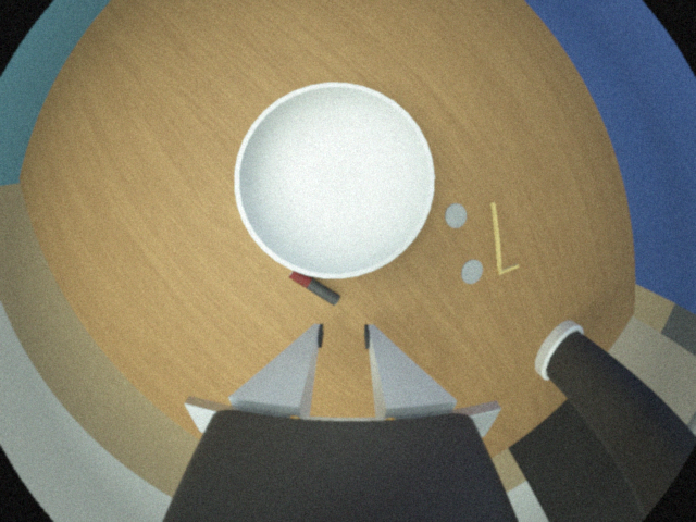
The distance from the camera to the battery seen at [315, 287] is 19 cm.
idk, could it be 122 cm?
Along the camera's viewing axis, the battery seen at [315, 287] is 19 cm out.
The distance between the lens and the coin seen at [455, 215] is 19 cm.
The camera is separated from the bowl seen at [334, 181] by 18 cm.
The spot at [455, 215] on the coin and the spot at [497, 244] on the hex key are 5 cm apart.
